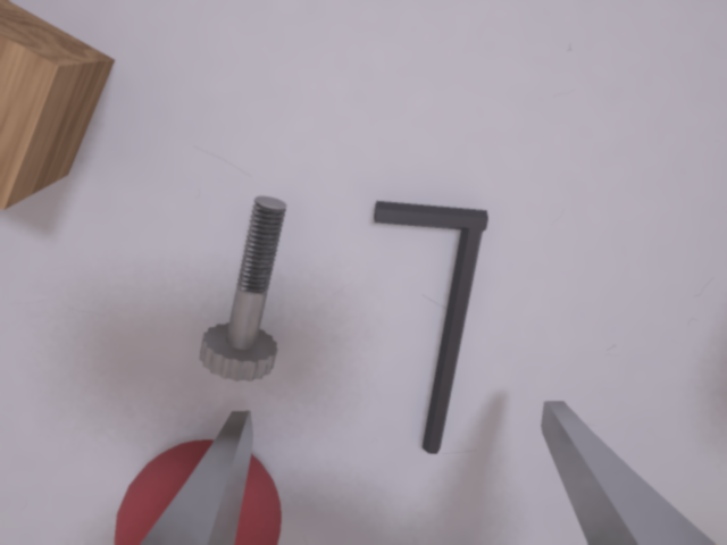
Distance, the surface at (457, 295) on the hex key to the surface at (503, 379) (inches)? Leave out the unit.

1.4

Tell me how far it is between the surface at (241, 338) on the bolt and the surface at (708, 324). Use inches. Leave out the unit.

5.2

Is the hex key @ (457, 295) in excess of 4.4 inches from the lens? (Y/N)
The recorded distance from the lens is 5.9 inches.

Y

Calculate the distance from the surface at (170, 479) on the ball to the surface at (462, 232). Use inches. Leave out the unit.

3.7

